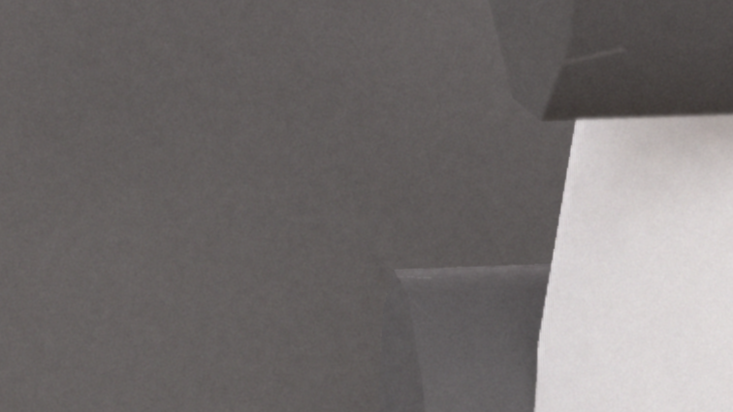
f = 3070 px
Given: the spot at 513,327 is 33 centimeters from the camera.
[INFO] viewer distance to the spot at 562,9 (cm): 21
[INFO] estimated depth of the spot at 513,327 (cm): 33
